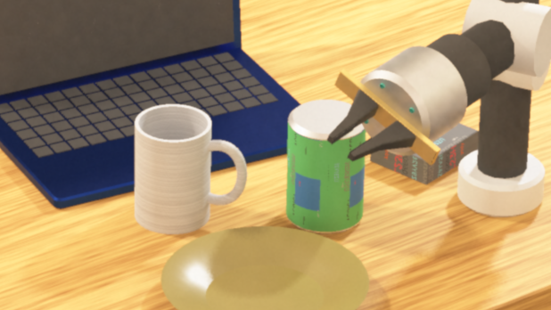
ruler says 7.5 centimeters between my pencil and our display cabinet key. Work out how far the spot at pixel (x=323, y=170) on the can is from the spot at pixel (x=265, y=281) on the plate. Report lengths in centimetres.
12 centimeters.
